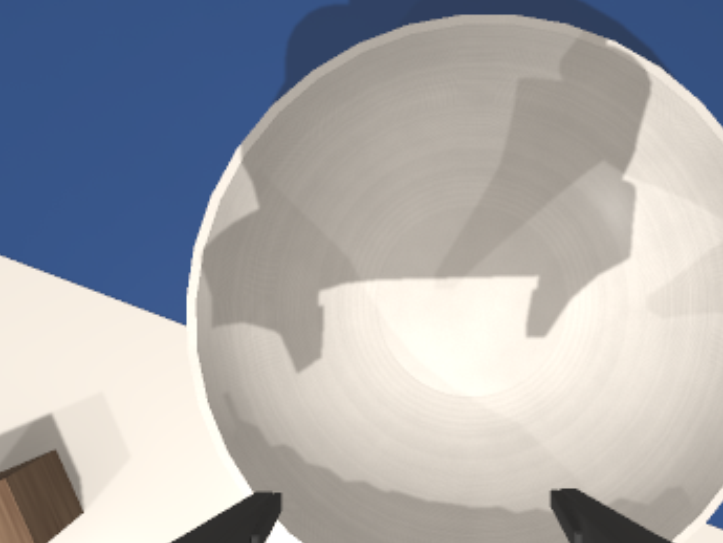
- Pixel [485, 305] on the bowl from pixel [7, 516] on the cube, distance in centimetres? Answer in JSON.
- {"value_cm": 19}
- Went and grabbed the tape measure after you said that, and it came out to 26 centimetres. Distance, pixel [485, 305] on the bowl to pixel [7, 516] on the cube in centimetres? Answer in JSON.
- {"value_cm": 26}
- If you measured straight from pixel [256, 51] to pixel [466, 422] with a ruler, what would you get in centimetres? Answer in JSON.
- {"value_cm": 23.8}
